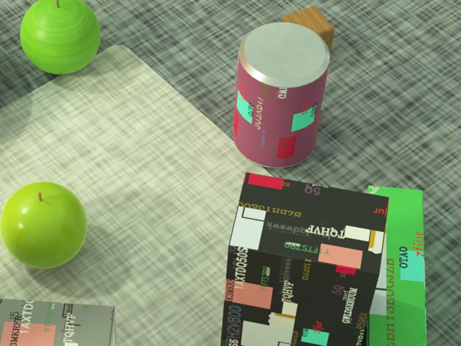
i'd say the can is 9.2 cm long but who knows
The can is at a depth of 91.8 cm.
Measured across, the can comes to 7.2 cm.
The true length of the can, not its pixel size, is 12.6 cm.
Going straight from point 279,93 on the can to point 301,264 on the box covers 20.5 cm.
